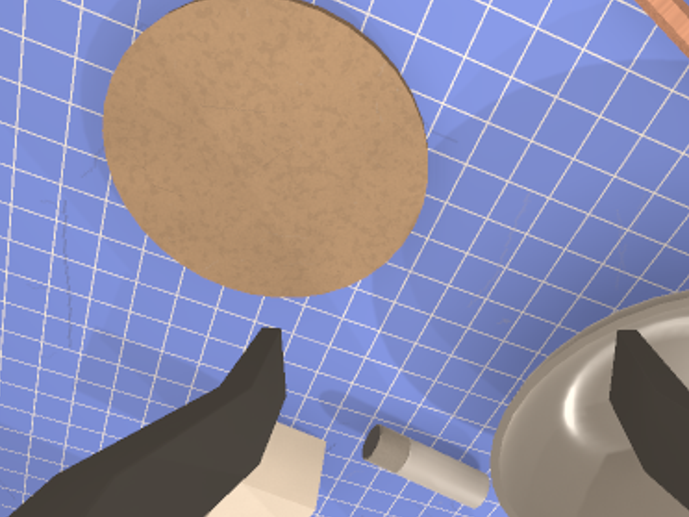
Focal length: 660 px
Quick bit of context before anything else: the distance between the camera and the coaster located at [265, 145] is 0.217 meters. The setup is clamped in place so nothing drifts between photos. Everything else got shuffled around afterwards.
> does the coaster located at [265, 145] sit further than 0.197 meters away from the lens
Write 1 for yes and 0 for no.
1
